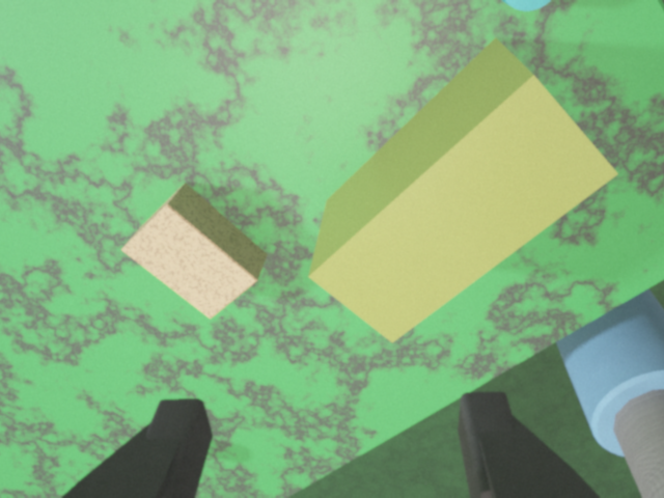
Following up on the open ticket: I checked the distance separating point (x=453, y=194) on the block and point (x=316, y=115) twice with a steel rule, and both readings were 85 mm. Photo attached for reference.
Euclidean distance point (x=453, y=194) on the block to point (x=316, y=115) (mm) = 85
